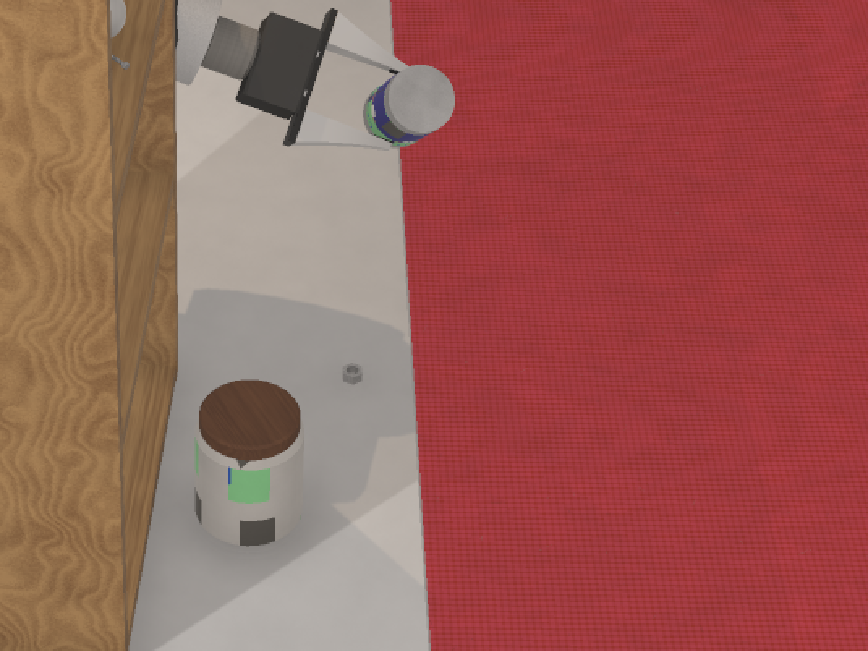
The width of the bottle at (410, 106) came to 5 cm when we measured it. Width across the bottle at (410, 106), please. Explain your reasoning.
Real span = 5.0 cm (given)
So the width is 5.0 cm.
